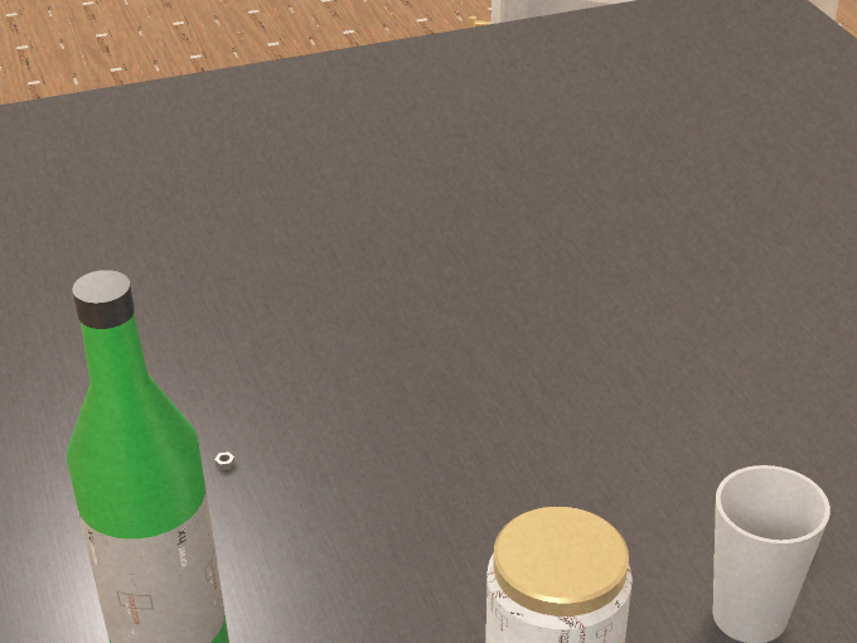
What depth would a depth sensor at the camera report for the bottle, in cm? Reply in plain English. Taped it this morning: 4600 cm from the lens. That 4600 cm doesn't fit this picture. I'd estimate 83.2 cm.
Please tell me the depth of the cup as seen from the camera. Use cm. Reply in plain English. I'd estimate 92.4 cm.
